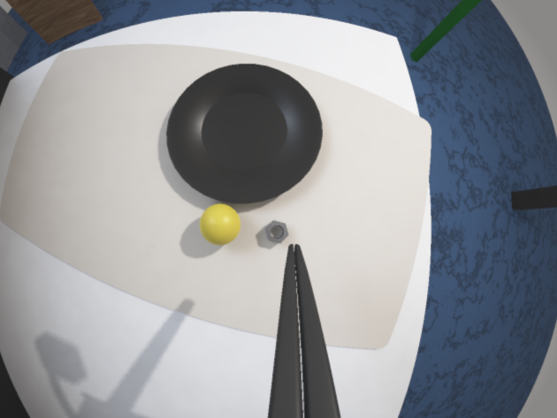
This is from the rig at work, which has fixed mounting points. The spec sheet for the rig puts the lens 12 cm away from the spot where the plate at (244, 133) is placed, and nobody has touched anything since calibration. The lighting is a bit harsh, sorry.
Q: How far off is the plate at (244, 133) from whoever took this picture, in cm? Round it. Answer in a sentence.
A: The answer is 12 cm.
